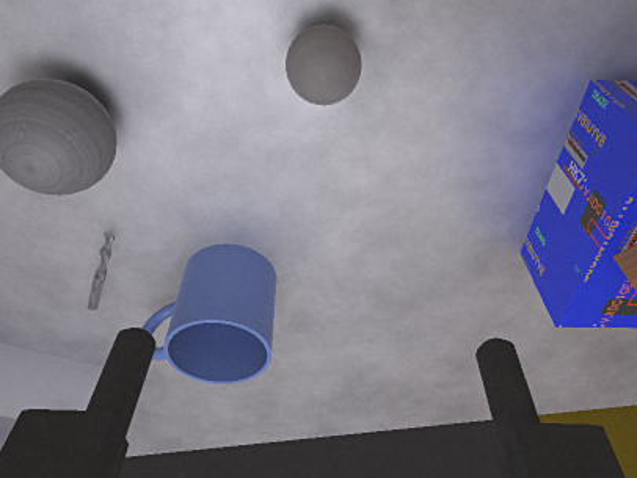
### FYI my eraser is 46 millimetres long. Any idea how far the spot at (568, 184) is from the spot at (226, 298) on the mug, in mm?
248 millimetres.

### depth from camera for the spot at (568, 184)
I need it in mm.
325 millimetres.

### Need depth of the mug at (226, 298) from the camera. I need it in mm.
345 millimetres.

